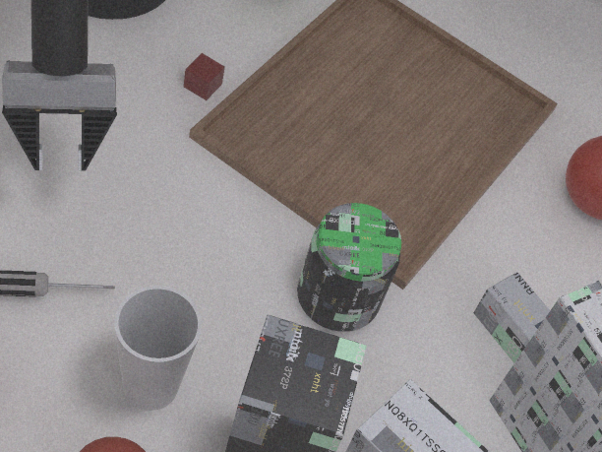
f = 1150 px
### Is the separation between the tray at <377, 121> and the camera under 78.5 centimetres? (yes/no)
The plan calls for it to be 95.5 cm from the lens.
No.

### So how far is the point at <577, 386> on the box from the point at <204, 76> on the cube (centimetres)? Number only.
47.7

